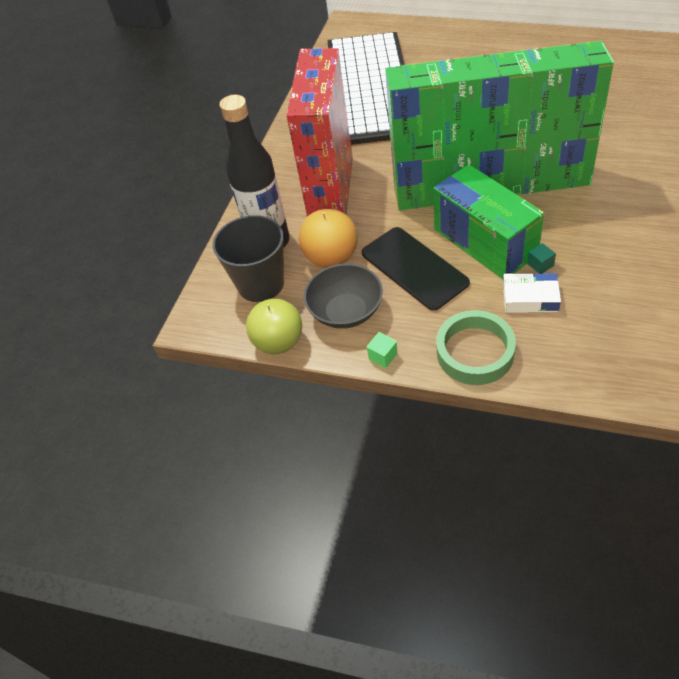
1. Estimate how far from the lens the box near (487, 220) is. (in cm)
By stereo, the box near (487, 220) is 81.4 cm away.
81.4 cm.
